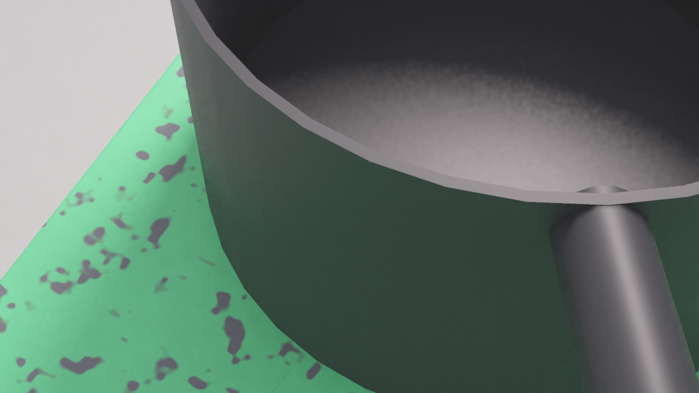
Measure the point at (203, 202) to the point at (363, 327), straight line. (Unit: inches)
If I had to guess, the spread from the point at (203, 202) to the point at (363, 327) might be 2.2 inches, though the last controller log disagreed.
They're about 3.6 inches apart.
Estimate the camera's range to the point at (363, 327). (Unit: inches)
13.1 inches or so.
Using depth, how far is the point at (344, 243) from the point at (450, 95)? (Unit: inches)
Roughly 5.3 inches in a straight line.
